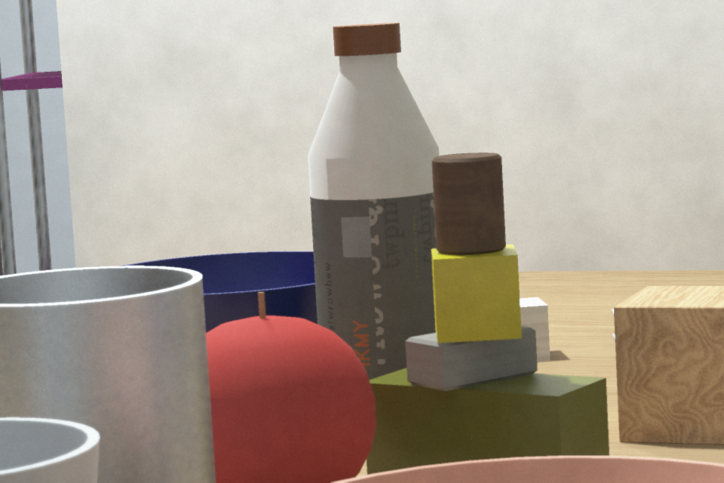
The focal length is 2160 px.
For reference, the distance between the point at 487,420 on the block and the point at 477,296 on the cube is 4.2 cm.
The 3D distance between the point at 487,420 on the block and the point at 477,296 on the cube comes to 4.2 cm.
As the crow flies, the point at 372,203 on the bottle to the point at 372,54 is 5.5 cm.
